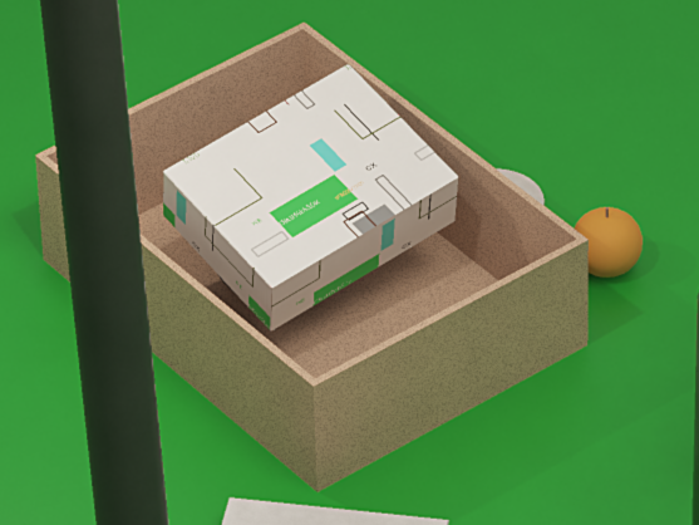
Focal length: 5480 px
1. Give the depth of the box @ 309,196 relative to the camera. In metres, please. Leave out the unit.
4.75
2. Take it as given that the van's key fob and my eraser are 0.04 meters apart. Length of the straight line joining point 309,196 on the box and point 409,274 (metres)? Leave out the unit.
0.17
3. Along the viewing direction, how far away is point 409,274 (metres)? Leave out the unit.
4.88
